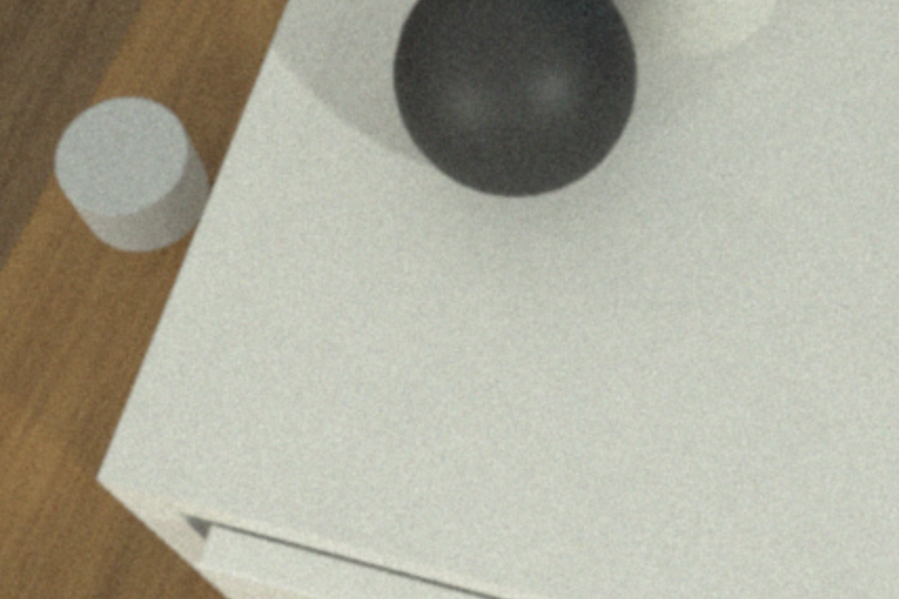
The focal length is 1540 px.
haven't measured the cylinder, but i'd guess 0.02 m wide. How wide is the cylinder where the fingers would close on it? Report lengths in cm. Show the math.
Depth ≈ 63.0 cm
Edge pixels: (75, 203), (191, 145)
Size in pixels = √((191 − 75)² + (203 − 145)²) = 130 px
Actual size = depth × size in pixels / focal length = 63.0 × 130 / 1540 = 5.3 cm
